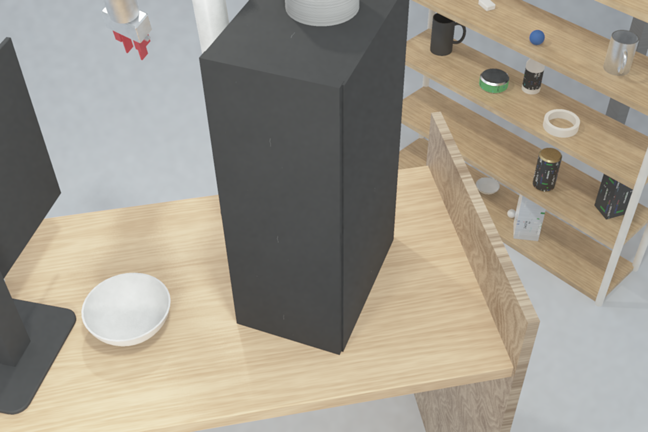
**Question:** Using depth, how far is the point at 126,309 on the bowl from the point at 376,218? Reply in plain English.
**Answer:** Close to 0.48m.

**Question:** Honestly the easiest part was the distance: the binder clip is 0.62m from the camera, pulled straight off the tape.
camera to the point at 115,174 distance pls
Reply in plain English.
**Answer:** About 2.91m from the camera.

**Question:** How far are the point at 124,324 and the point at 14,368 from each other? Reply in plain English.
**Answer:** Close to 0.19m.

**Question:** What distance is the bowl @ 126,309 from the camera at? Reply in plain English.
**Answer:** The depth is 1.49m.

